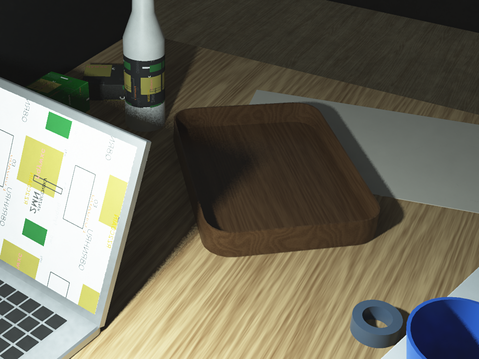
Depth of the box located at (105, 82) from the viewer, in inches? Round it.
47 inches
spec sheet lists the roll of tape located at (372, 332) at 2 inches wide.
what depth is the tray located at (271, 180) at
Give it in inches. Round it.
40 inches
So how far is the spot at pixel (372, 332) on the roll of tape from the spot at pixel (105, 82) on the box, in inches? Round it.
25 inches
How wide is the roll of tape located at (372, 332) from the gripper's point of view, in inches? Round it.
2 inches
